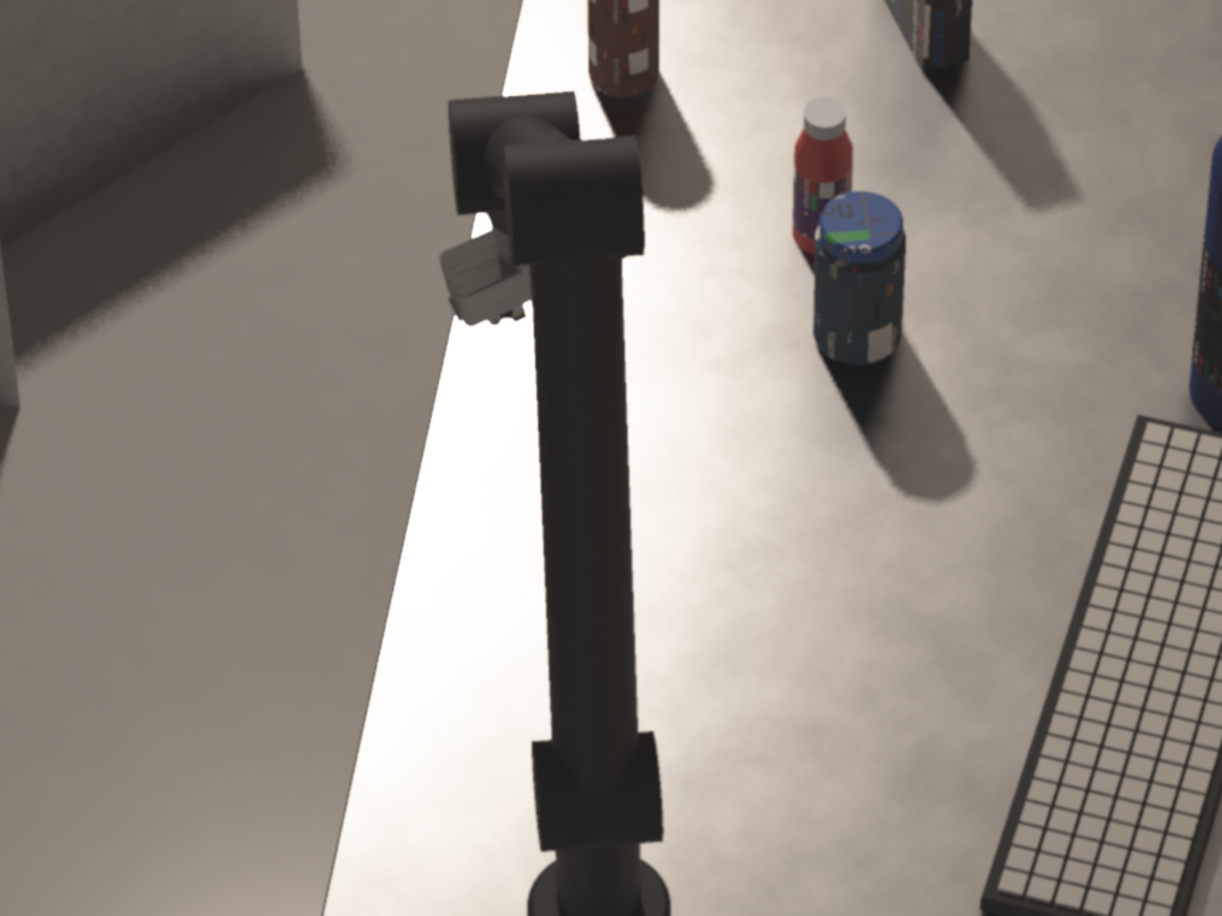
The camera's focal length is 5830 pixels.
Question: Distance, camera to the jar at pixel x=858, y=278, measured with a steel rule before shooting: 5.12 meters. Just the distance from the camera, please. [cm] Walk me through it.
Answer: Distance = 512.0 cm (your figure)
So the depth is 512.0 cm.
